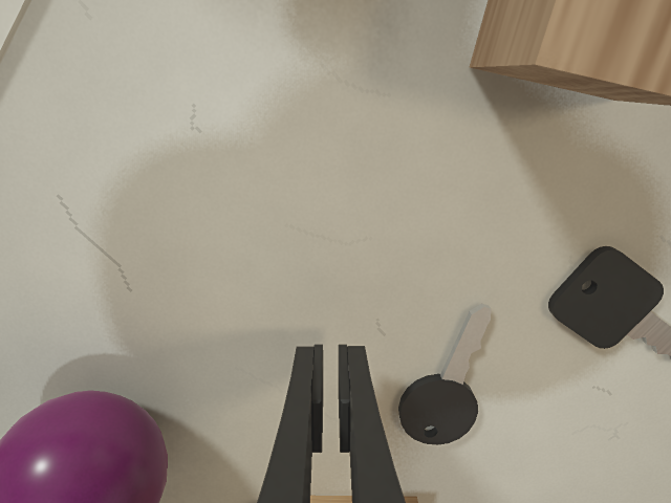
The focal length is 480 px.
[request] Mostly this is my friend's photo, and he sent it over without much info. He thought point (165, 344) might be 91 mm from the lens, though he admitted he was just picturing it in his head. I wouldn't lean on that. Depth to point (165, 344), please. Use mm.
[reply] 128 mm
